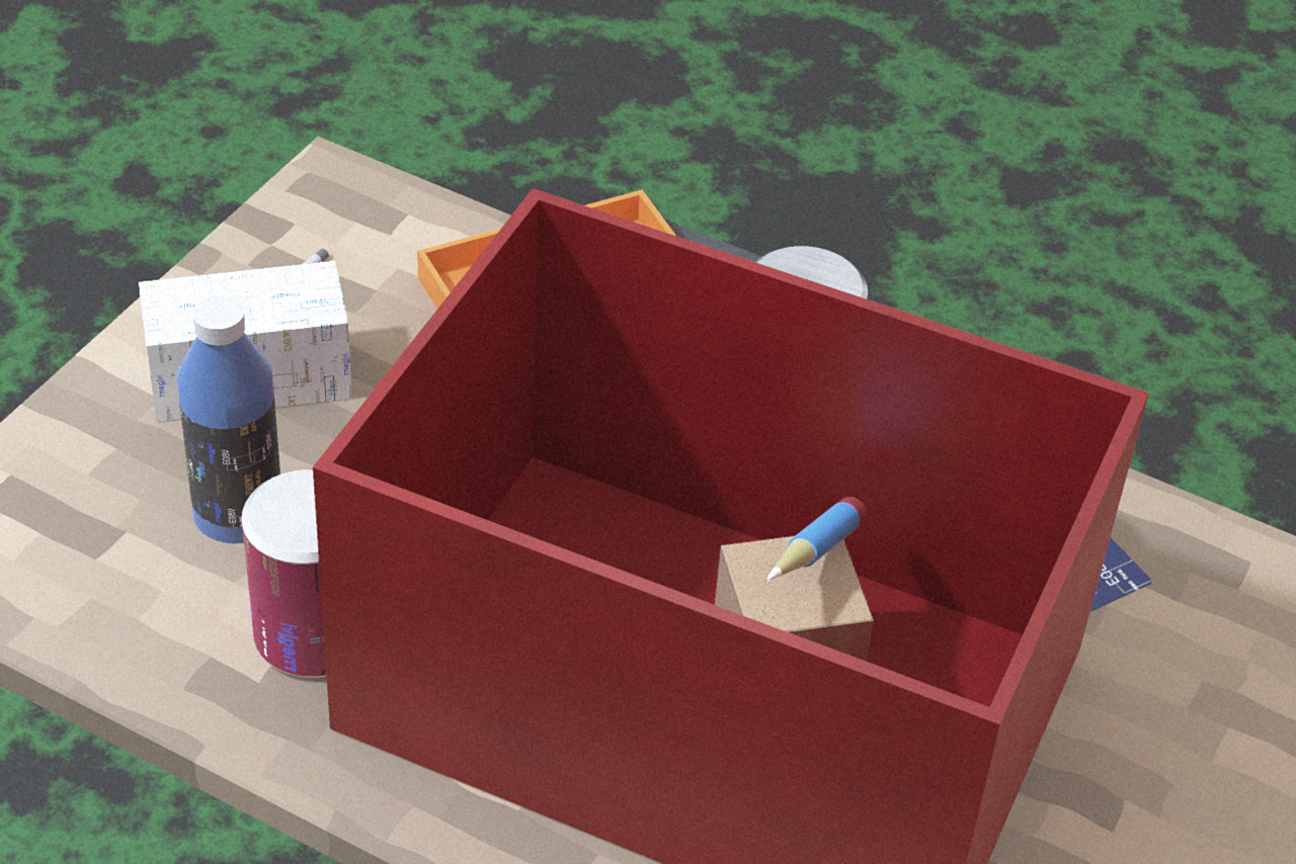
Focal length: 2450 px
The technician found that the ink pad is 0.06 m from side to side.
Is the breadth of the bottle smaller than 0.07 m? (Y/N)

Y

